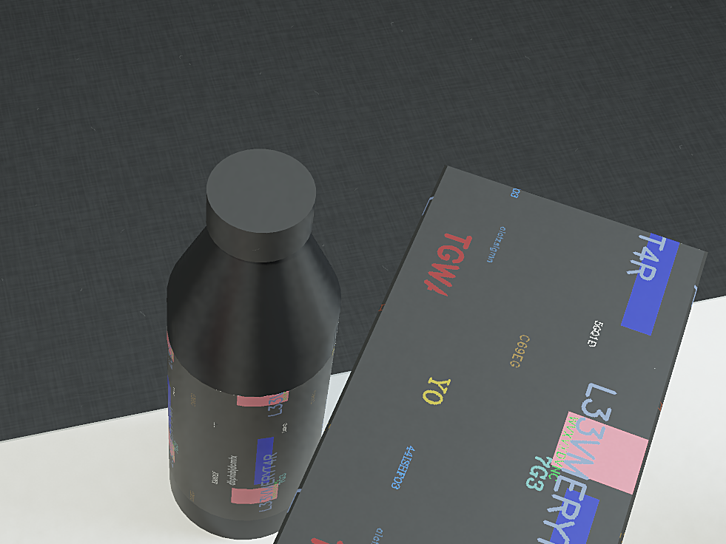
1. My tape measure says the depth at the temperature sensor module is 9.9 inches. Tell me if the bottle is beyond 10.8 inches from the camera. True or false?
true
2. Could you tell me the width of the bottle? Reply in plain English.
About 2 inches.
